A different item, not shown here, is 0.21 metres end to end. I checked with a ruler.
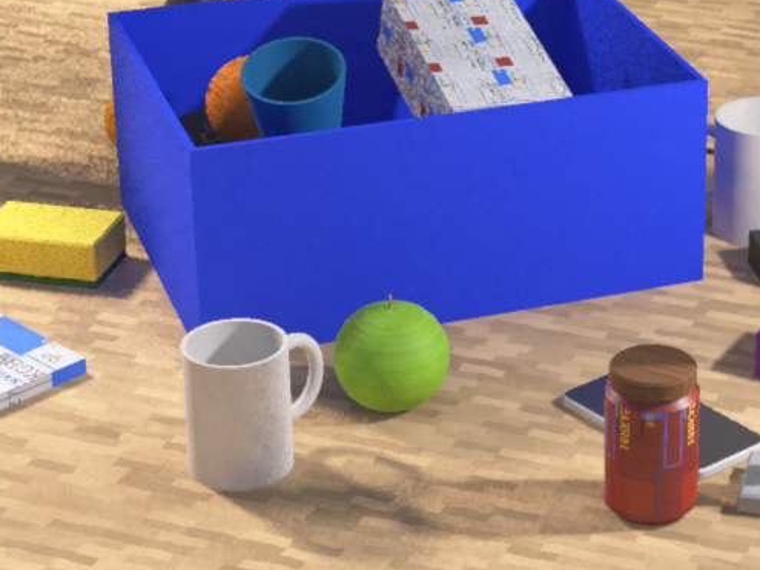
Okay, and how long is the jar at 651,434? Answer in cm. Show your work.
Depth ≈ 166.9 cm
Edge pixels: (649, 524), (654, 345)
Size in pixels = sqrt((654 - 649)^2 + (524 - 345)^2) = 179 px
Focal length ≈ 2540 px
True size = depth * size in pixels / focal length = 166.9 * 179 / 2540 = 11.8 cm
